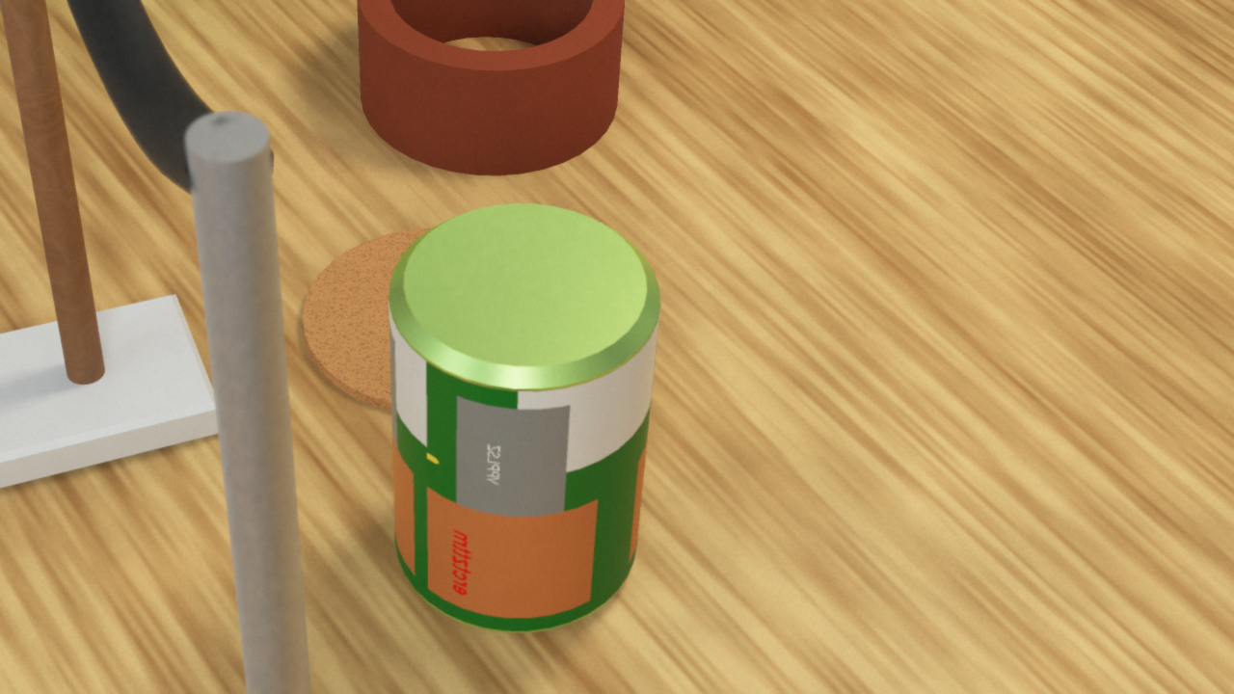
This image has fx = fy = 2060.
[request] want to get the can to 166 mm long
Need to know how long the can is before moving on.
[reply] 126 mm
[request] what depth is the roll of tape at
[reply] 735 mm
